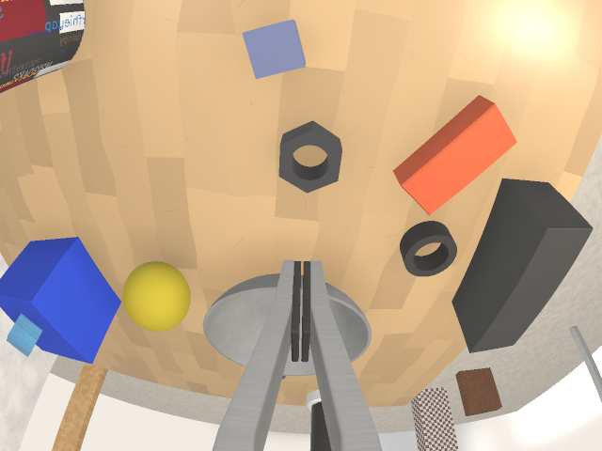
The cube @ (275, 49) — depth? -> approx. 13.7 cm
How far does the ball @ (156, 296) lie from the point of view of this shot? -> approx. 22.6 cm
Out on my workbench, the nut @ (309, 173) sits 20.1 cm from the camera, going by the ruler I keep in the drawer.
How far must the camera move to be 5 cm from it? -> 15.1 cm
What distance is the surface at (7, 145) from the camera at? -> approx. 19.2 cm
